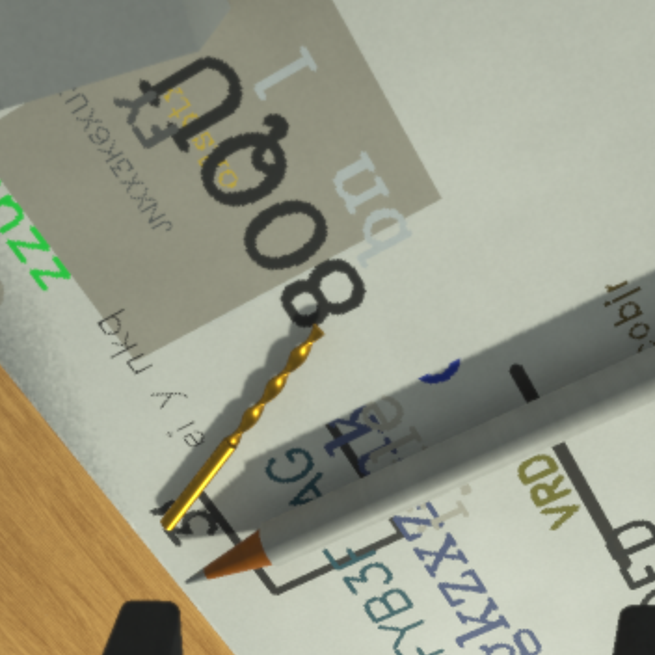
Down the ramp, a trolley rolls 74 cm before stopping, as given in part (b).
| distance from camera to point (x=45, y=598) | 133.7 cm. |
